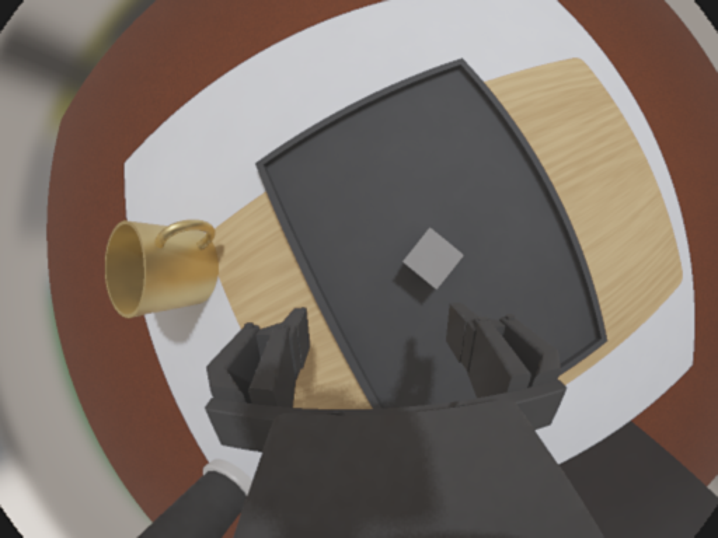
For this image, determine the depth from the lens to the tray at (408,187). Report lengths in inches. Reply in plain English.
Close to 8.6 inches.
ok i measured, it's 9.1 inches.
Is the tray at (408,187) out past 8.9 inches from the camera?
Yes.
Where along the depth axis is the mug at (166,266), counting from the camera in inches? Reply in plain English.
The camera is 7.8 inches from the mug at (166,266).
